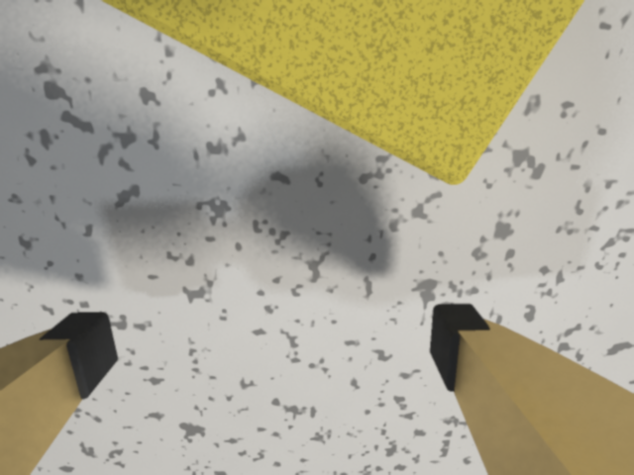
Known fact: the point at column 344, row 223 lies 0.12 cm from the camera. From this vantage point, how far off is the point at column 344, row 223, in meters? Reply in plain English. 0.12 cm can't be right. It looks like about 0.125 m.
